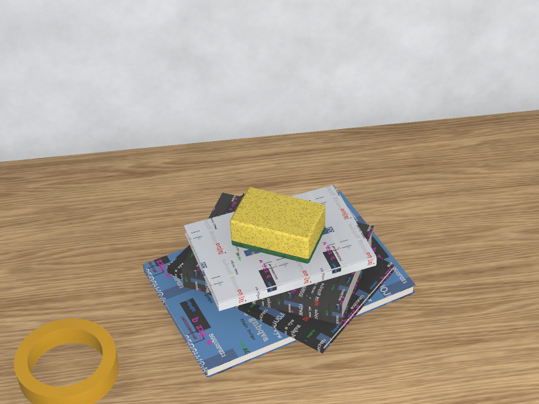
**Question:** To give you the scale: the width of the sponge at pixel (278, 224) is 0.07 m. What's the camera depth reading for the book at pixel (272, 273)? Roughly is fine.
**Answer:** 1.29 m

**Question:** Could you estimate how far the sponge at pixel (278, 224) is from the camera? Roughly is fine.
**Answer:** 1.29 m

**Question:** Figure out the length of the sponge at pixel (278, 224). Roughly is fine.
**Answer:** 0.1 m

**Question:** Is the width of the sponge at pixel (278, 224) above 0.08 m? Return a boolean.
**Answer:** False

